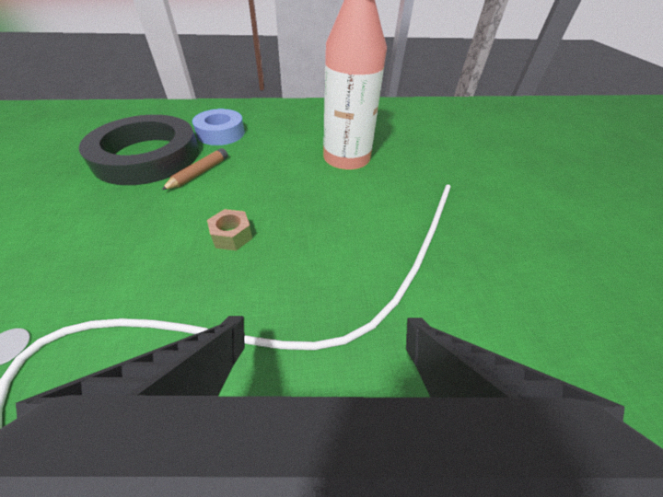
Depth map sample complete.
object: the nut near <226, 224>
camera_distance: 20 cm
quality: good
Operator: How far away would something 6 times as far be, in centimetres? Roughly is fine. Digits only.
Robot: 120
